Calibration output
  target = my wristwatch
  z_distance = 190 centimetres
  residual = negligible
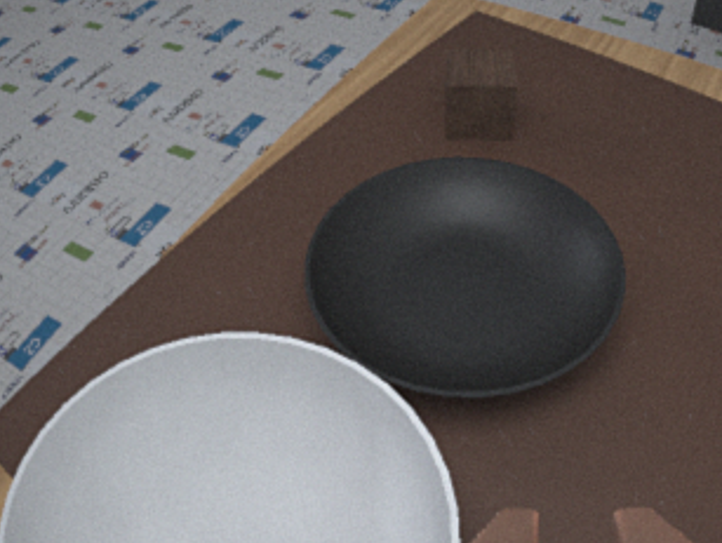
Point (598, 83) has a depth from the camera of 58 centimetres.
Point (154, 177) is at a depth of 164 centimetres.
